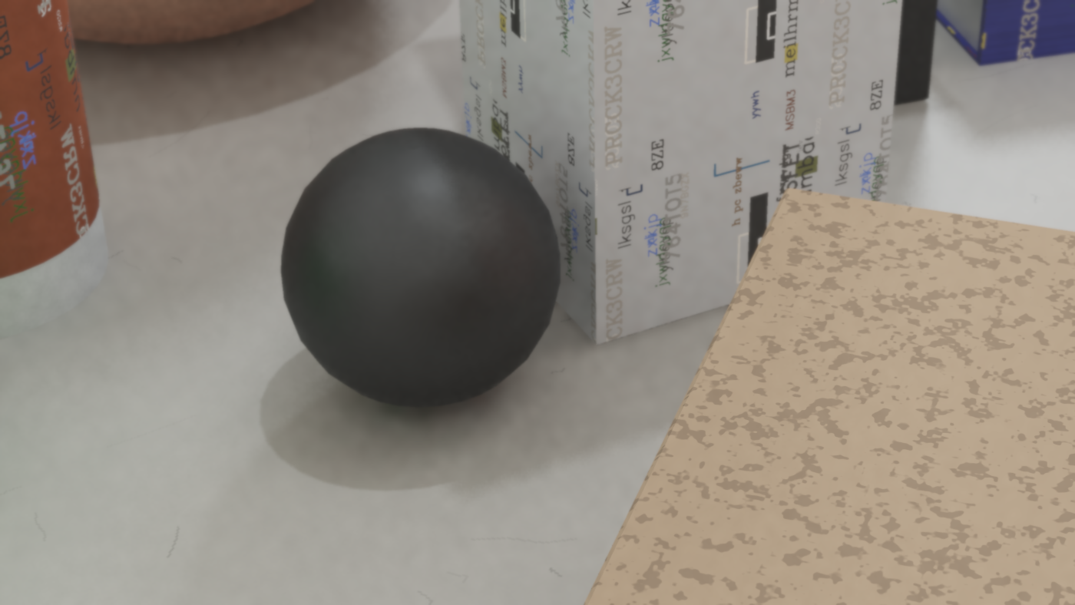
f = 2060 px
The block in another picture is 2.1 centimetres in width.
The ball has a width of 5.5 centimetres.
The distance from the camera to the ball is 39.2 centimetres.
